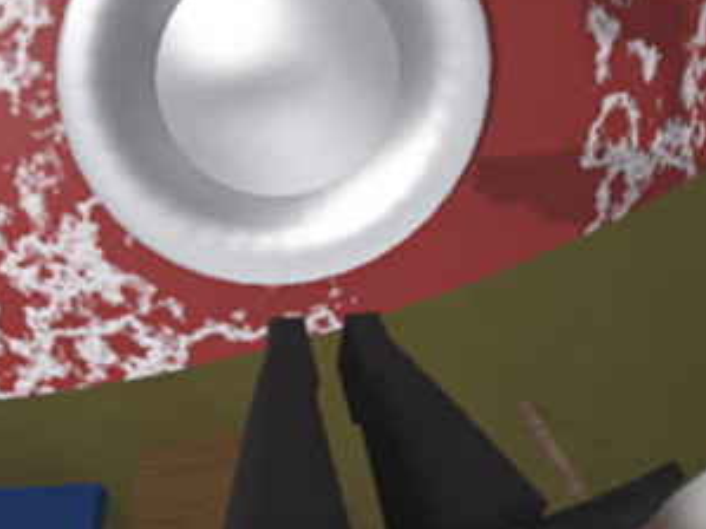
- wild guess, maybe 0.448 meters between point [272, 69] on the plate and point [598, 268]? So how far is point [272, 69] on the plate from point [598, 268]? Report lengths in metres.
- Taking depth into account, point [272, 69] on the plate and point [598, 268] are 1.826 meters apart.
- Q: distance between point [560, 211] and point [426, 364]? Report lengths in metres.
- Measured in 3D, the distance from point [560, 211] to point [426, 364] is 1.466 meters.
